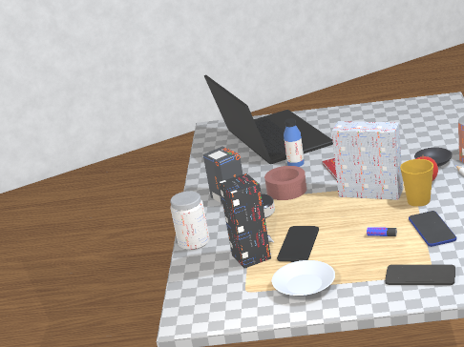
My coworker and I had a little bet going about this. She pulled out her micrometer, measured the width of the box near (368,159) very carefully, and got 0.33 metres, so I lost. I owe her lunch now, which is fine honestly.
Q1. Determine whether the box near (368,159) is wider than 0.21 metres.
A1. yes

